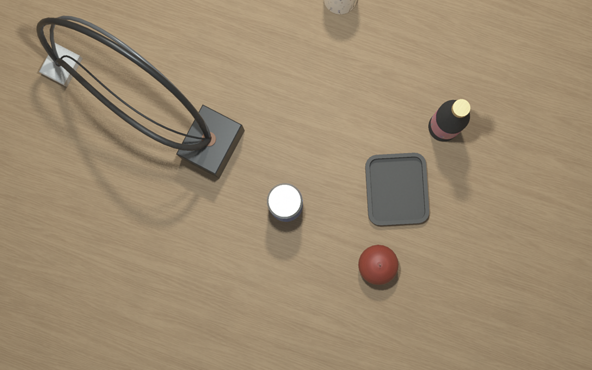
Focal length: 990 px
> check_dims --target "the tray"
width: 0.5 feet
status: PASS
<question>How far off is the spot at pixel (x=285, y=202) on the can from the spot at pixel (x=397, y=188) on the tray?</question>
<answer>1.1 feet.</answer>
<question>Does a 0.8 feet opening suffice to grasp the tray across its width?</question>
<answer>Yes.</answer>
